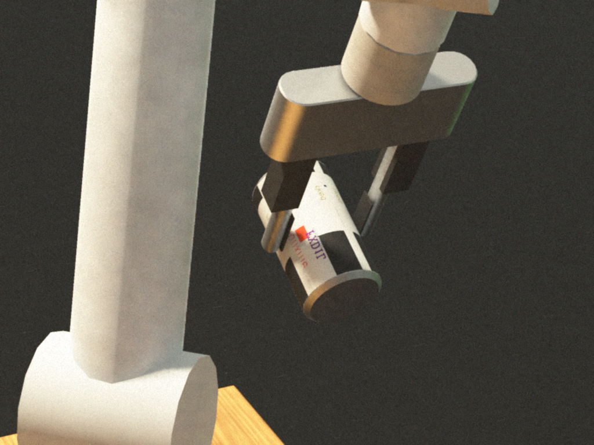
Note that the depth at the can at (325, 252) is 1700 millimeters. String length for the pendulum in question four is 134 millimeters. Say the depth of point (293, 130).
1550 millimeters.
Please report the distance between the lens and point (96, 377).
1188 millimeters.
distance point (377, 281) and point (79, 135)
2868 millimeters.
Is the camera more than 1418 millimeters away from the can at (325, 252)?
Yes.
